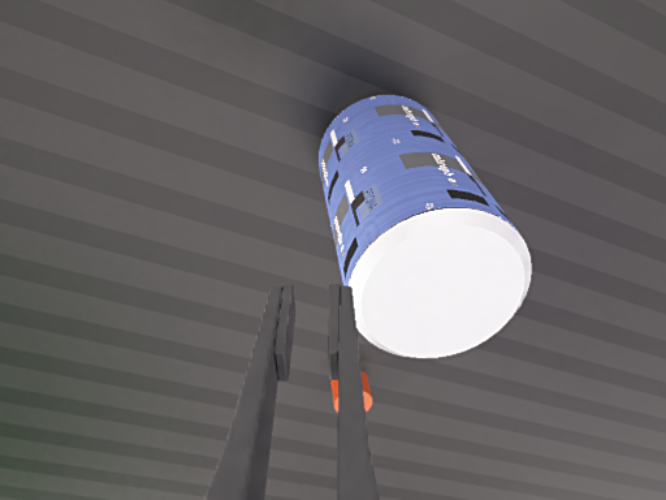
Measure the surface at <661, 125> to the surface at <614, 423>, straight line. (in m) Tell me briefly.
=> About 0.256 m, straight-line.
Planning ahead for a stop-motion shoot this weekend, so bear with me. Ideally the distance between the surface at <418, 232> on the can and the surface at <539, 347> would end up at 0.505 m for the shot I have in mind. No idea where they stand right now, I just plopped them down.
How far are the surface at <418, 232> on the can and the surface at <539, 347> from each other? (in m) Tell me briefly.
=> ~0.252 m
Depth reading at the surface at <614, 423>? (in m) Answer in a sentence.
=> It's about 0.449 m away.
